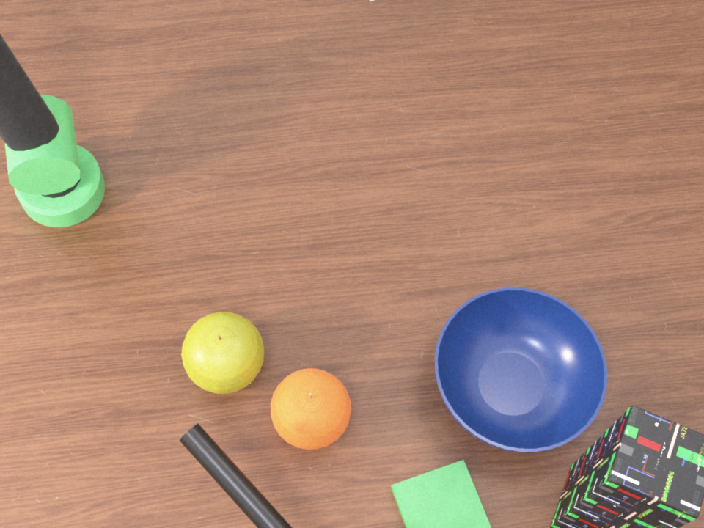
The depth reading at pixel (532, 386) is 0.98 meters.
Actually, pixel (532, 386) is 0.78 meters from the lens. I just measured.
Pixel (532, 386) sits 0.78 meters from the camera.
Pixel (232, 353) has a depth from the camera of 0.73 meters.
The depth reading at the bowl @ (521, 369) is 0.79 meters.
